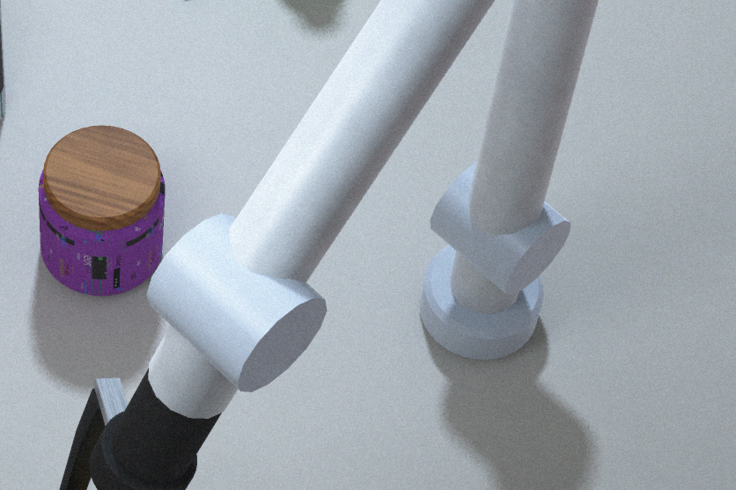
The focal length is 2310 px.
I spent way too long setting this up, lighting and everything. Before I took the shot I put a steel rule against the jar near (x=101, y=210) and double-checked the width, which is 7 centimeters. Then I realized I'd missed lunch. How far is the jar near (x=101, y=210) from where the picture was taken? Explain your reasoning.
True size ≈ 7.0 cm (given)
Endpoints: (39, 210), (164, 210)
Size in the image = 164 − 39 = 125 px
Distance from the camera = focal length × true size / size in the image = 2310 × 7.0 / 125 = 129.4 cm
